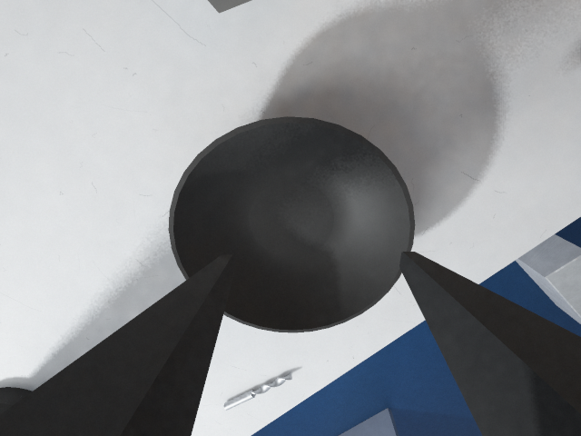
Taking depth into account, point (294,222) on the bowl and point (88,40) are 17.3 centimetres apart.
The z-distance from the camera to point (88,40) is 15.4 centimetres.
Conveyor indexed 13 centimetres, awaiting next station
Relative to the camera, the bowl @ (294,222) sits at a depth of 20 centimetres.
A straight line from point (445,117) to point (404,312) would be 17.3 centimetres long.
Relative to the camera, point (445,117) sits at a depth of 17.1 centimetres.
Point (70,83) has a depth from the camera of 16.4 centimetres.
